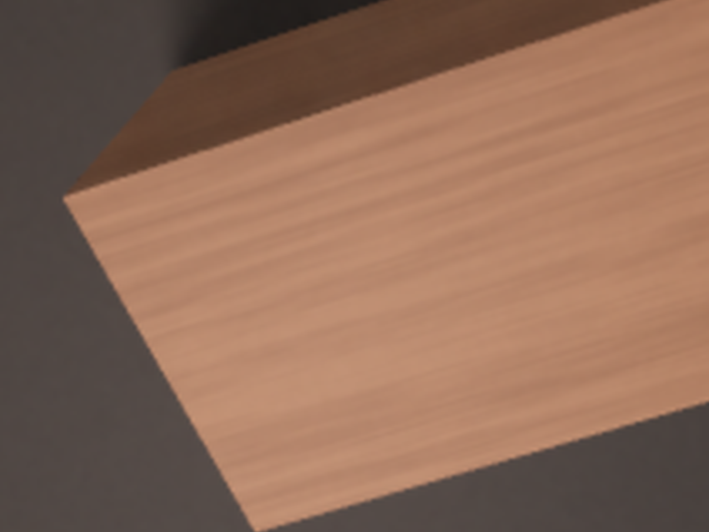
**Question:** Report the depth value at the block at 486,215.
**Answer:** 16.4 centimetres

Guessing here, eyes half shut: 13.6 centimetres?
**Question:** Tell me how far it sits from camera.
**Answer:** 16.4 centimetres

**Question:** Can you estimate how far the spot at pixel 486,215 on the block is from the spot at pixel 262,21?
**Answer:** 6.3 centimetres

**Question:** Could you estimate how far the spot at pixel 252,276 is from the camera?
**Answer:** 17.3 centimetres

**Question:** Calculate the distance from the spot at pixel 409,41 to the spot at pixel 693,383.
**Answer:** 6 centimetres

